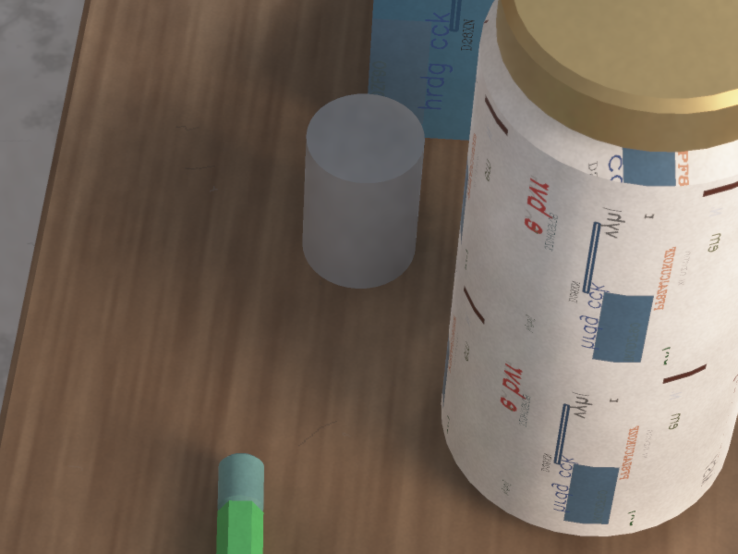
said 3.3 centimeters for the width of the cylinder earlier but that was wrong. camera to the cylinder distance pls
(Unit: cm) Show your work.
Actual span: about 2.8 cm
Edges: (304, 188), (419, 193)
Apparent span = sqrt((419 - 304)^2 + (193 - 188)^2) = 115 px
Focal length: about 2810 px
Depth = focal length * actual span / apparent span = 2810 * 2.8 / 115 = 68.4 cm
